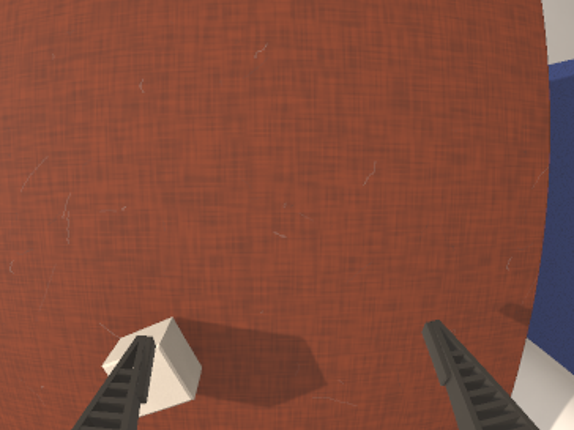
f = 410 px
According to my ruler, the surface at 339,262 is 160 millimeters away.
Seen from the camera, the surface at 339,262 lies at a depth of 160 millimeters.
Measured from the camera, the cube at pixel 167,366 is 135 millimeters away.
